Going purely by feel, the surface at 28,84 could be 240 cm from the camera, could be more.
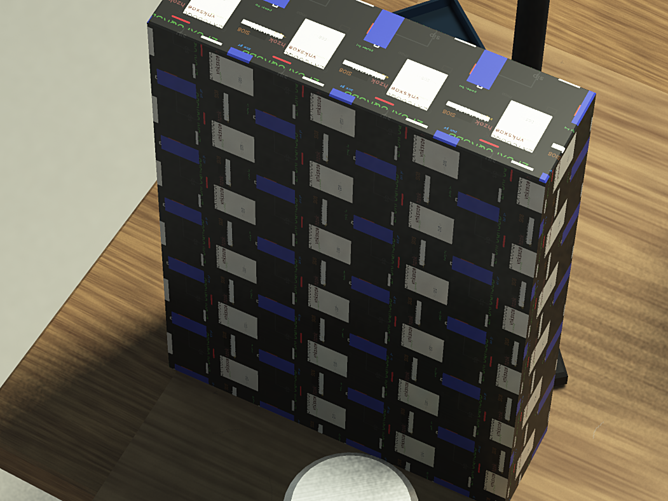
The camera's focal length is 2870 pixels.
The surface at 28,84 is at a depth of 264 cm.
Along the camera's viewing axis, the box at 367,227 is 136 cm out.
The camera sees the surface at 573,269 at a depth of 160 cm.
